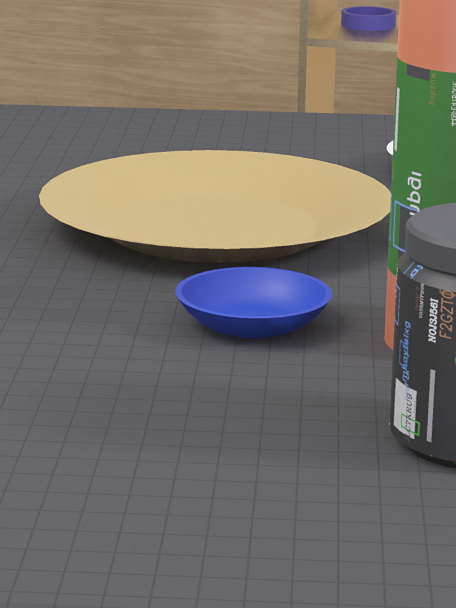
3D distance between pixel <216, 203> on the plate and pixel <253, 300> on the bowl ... 19.2 centimeters
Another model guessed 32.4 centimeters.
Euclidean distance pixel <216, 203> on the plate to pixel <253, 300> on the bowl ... 19.2 centimeters
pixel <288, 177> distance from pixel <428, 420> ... 42.8 centimeters
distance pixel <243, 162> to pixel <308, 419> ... 39.5 centimeters
